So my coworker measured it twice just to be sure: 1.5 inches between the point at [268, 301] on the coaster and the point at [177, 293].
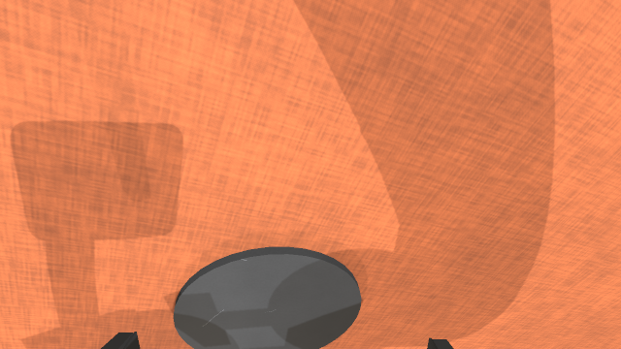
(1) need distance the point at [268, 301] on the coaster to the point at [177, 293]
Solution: The Euclidean distance from the point at [268, 301] on the coaster to the point at [177, 293] measures 1.5 inches.
